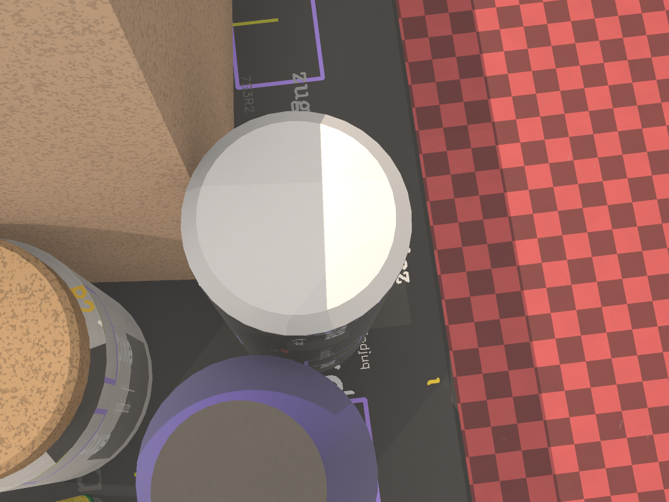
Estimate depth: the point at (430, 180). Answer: Roughly 121.2 cm.
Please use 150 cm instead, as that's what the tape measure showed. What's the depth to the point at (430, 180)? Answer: 150 cm.
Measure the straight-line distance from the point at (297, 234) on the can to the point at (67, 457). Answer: Roughly 12.7 cm.
